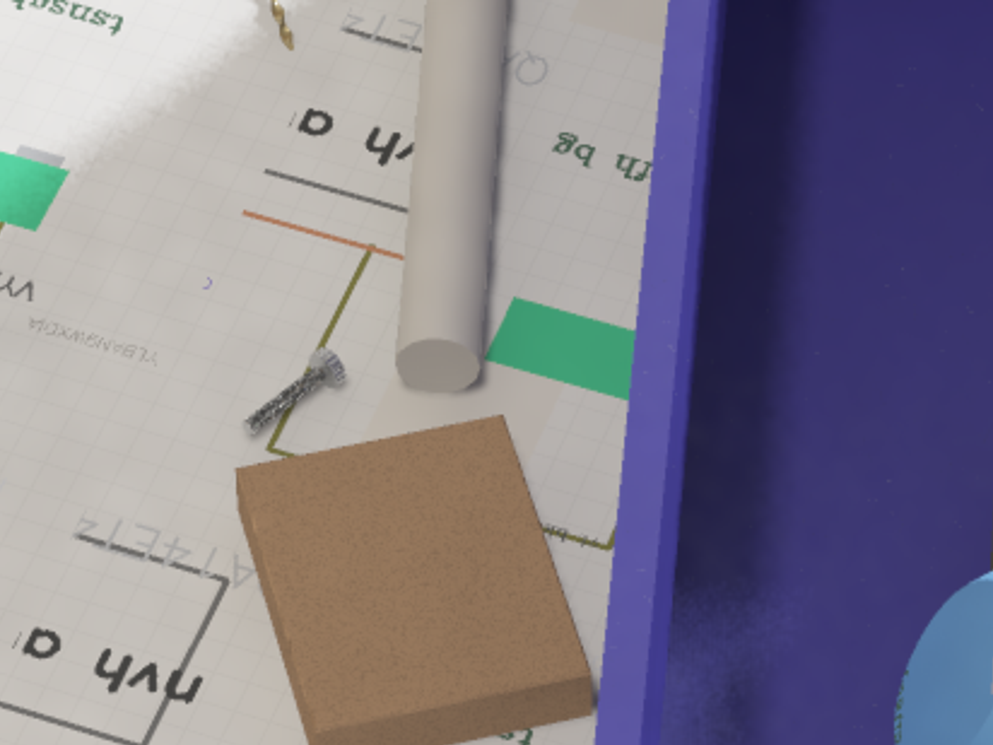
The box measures 0.08m across.
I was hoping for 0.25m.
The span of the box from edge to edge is 0.08m.
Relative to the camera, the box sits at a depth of 1.6m.
